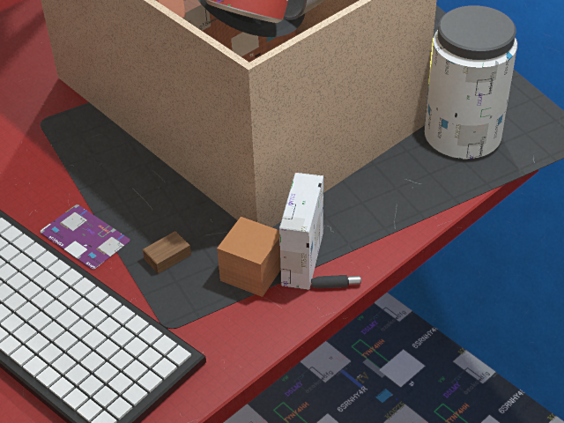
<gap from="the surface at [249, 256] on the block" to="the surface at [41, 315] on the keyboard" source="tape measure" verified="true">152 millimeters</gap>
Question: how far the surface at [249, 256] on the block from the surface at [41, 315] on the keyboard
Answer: 152 millimeters

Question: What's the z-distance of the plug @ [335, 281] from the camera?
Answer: 745 millimeters

